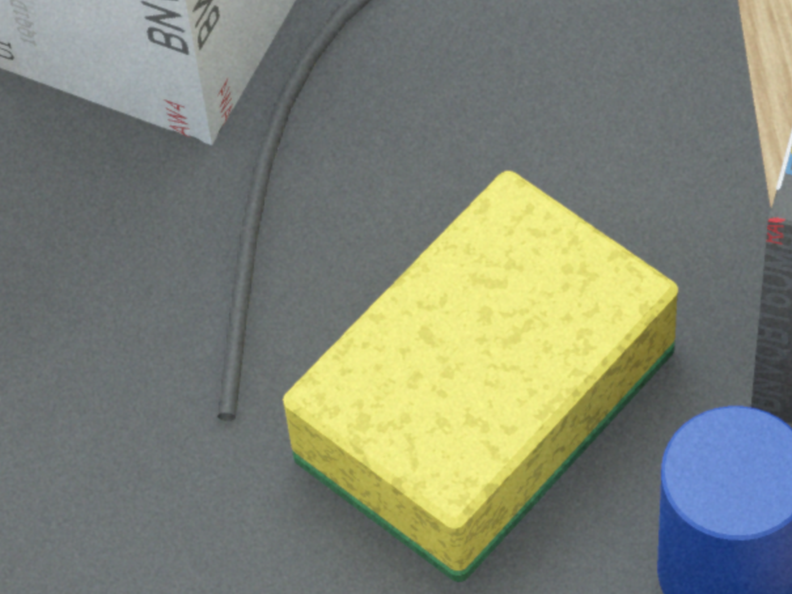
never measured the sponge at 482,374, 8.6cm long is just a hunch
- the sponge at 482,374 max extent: 9.7cm
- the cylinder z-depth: 79.2cm
